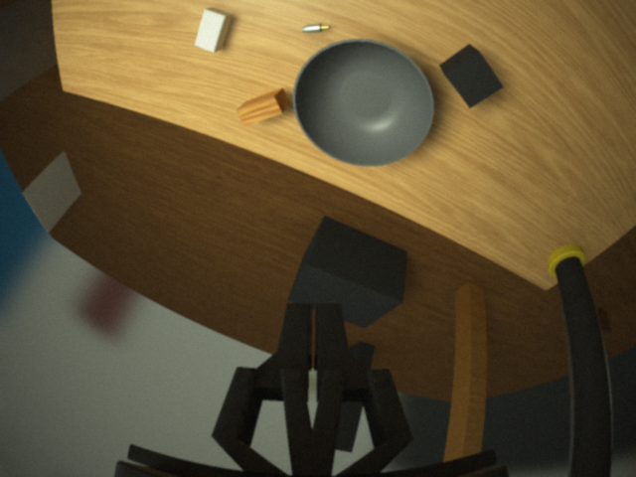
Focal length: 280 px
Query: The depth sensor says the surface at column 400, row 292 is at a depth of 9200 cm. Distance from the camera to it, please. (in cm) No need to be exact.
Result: It looks closer to 139 cm, so I'd double-check that 9200 cm.
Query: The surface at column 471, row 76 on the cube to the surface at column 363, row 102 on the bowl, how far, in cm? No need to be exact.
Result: 15 cm.
